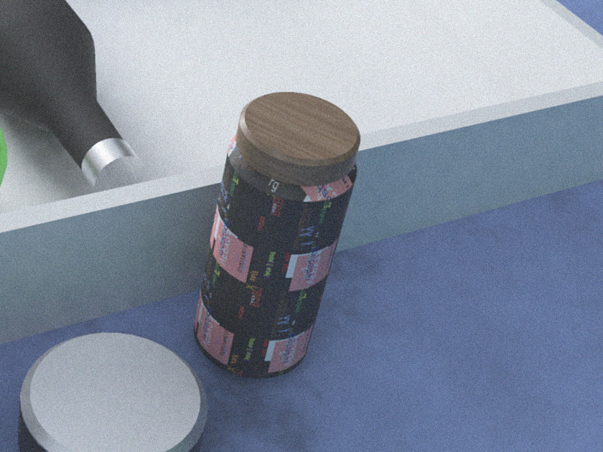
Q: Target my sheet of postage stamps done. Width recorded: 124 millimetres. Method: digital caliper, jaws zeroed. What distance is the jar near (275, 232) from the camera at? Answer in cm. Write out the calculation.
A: Actual span ≈ 5.9 cm
Edges: (213, 223), (336, 247)
Span in pixels = √((336 − 213)² + (247 − 223)²) = 125 px
Focal length ≈ 1200 px
Distance = focal length × actual span / span in pixels = 1200 × 5.9 / 125 = 56.6 cm
